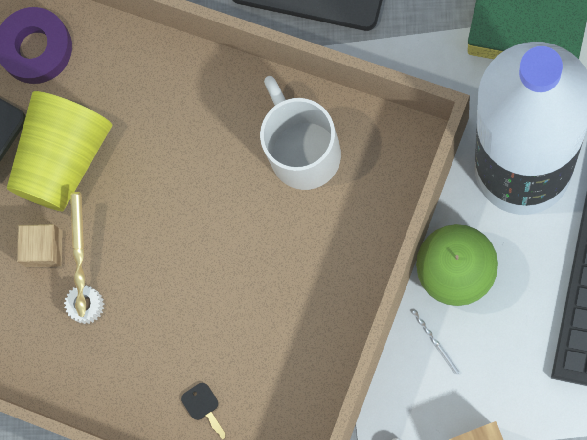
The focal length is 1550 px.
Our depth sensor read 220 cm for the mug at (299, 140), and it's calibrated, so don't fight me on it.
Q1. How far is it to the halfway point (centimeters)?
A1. 110 cm

